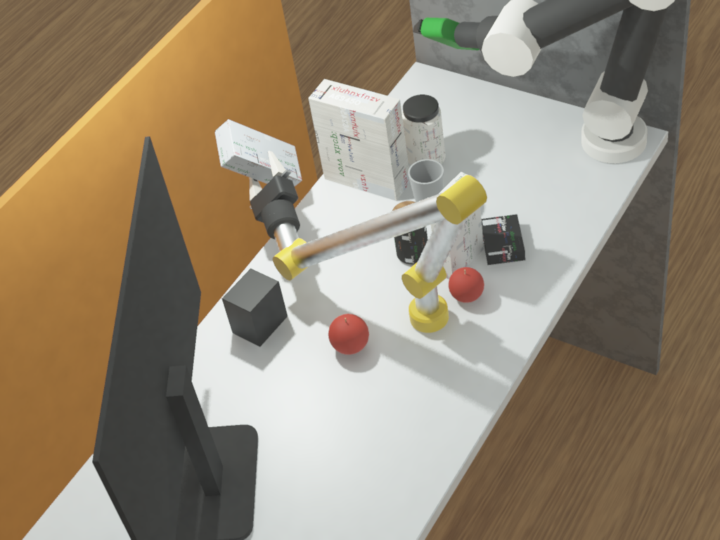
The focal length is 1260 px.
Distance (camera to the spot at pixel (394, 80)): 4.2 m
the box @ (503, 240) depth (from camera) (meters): 2.44
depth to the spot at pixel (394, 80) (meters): 4.2
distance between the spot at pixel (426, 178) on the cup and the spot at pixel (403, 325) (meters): 0.34
